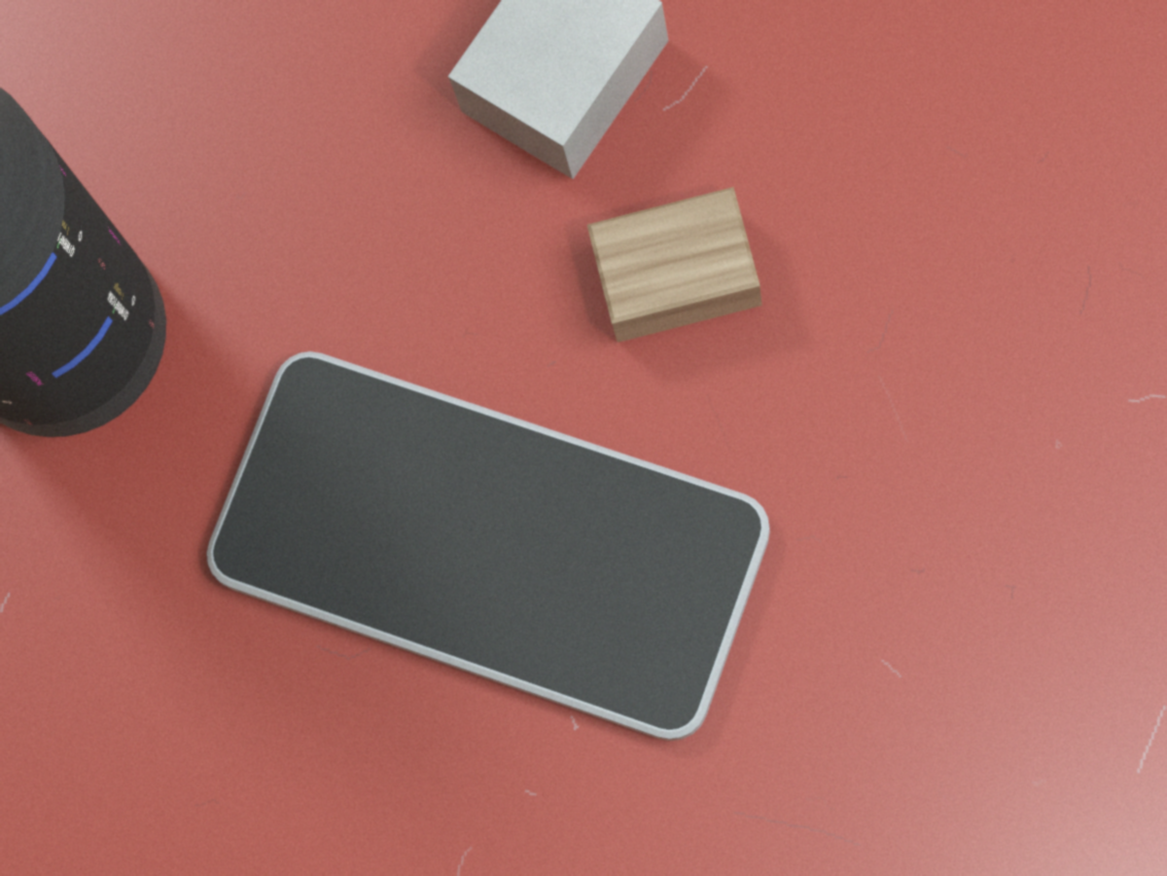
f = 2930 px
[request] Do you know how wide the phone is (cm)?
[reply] 7
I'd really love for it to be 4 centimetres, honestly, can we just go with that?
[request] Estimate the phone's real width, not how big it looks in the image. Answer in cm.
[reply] 7
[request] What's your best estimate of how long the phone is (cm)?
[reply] 15
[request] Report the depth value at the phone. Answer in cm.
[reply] 83
